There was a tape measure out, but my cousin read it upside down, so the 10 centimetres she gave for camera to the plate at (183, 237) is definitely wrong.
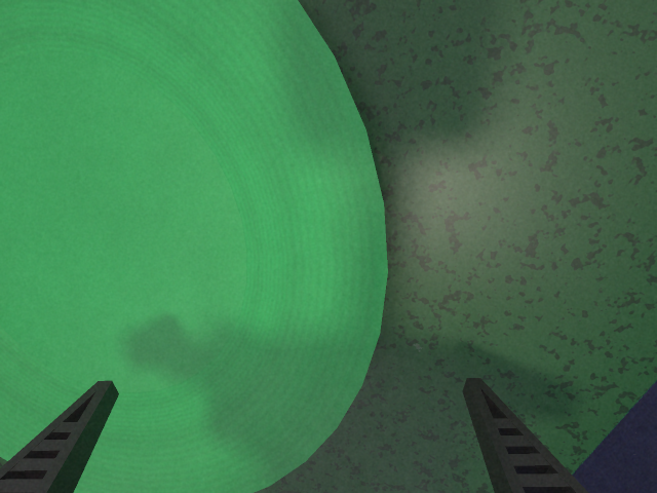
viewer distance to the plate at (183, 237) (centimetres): 13.2
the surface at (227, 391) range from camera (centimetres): 14.1
